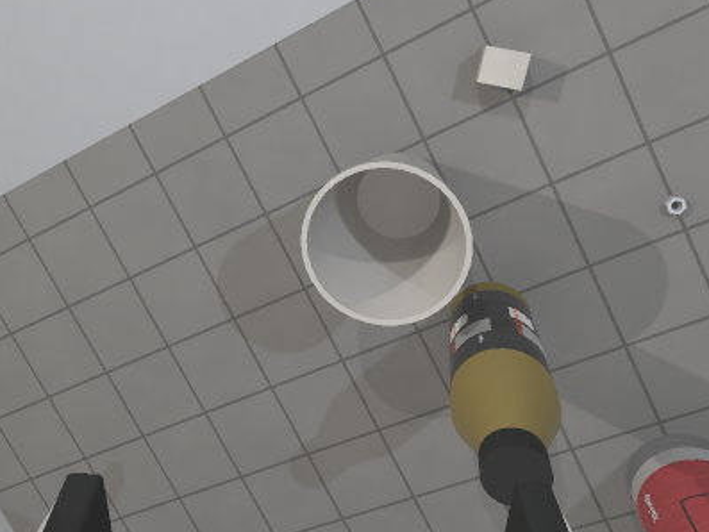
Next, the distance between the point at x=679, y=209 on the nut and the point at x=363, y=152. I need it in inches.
8in
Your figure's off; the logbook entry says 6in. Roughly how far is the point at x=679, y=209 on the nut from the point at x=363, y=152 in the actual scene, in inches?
6in
